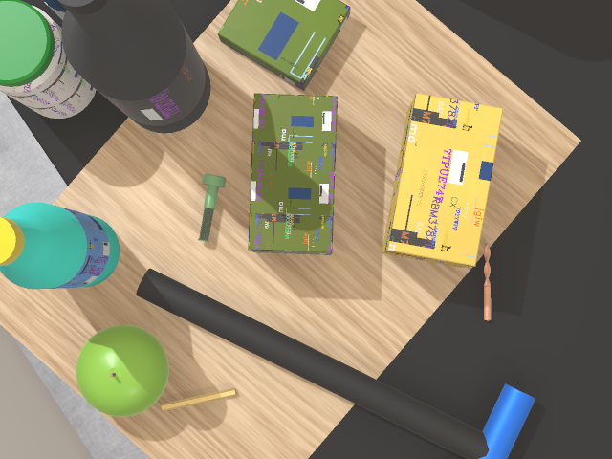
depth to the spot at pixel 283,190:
74.1 centimetres
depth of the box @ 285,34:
79.5 centimetres
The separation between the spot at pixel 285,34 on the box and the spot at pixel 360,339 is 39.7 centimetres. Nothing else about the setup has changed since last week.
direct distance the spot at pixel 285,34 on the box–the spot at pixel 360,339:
39.7 centimetres
